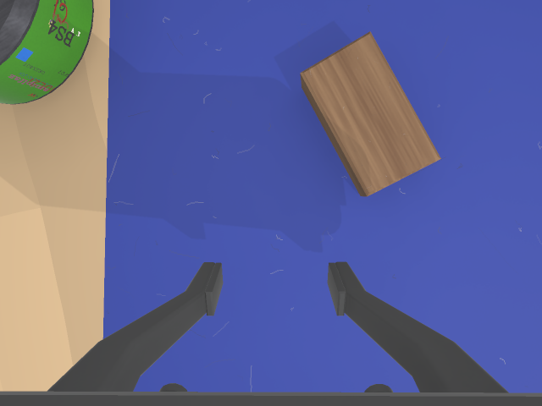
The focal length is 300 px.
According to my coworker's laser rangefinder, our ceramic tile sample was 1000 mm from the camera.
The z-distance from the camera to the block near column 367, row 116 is 109 mm.
